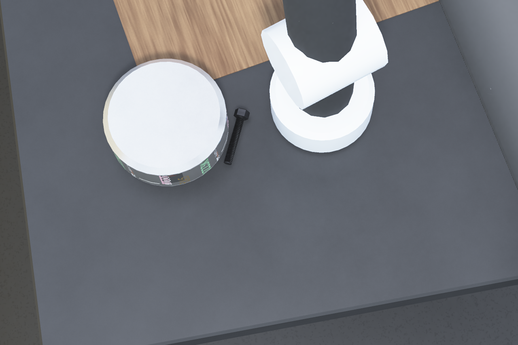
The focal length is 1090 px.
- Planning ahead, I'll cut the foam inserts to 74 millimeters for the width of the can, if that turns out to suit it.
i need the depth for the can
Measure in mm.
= 742
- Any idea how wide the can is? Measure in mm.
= 84
